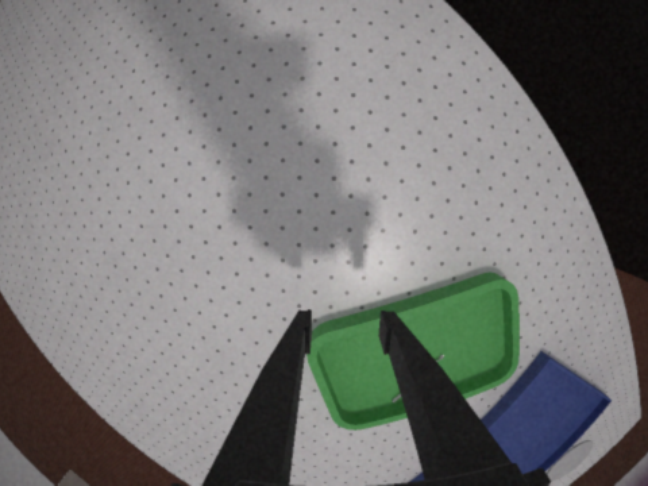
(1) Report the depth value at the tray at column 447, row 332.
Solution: roughly 21.5cm
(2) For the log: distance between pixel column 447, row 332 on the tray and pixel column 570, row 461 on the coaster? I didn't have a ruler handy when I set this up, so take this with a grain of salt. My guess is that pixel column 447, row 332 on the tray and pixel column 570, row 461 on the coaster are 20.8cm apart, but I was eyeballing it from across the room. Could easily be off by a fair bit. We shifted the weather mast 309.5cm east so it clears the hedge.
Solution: roughly 39.4cm
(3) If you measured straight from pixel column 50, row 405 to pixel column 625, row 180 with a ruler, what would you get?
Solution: roughly 295cm
